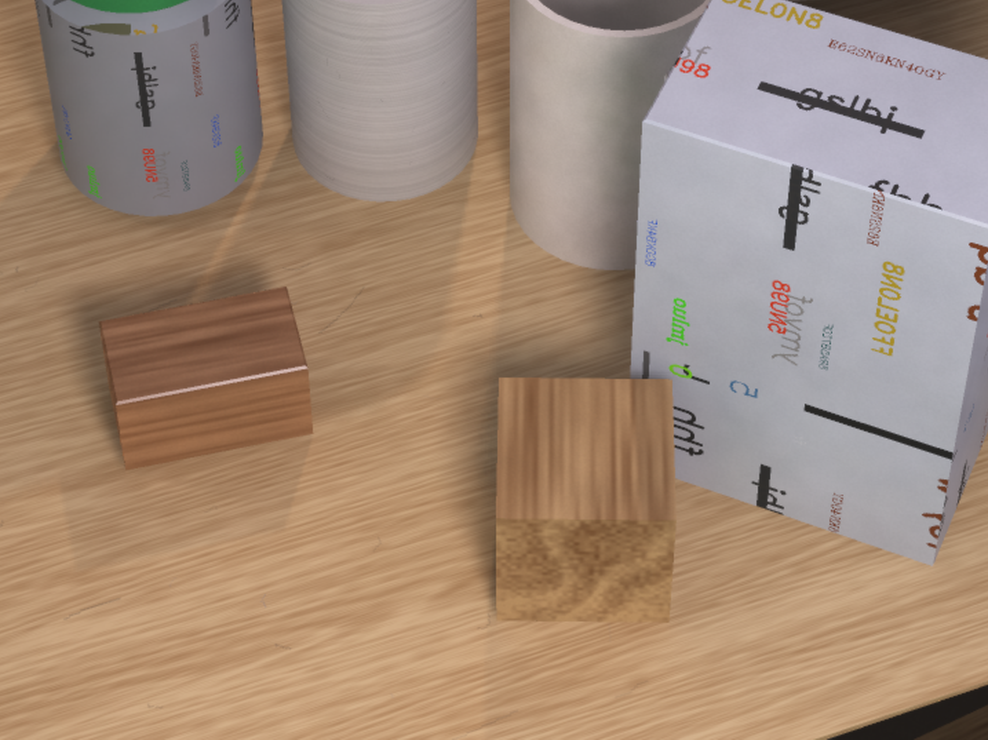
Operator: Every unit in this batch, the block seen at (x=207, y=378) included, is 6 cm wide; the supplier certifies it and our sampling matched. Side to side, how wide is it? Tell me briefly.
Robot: Edge to edge, the block seen at (x=207, y=378) spans 6 cm.
